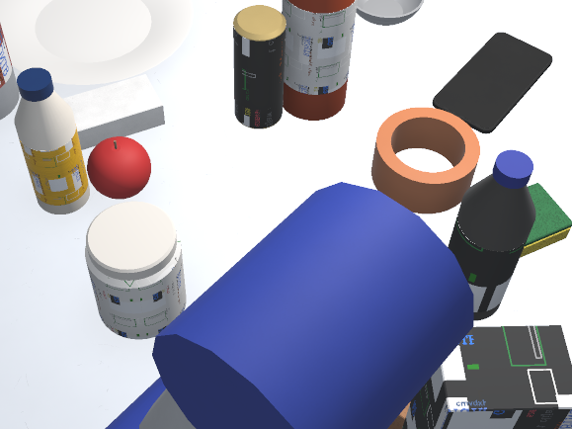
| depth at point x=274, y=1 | 43.9 in. |
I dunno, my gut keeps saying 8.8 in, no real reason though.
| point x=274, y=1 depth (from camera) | 43.9 in. |
